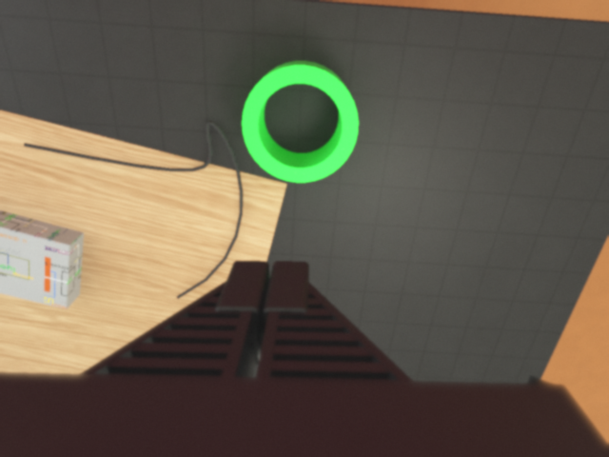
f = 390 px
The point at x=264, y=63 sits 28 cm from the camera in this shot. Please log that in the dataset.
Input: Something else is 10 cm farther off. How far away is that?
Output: 38 cm
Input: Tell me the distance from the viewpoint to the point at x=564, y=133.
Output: about 29.9 cm
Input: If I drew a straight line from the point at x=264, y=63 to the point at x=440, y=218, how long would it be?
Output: about 18.7 cm
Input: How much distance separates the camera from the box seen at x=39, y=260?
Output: about 33 cm
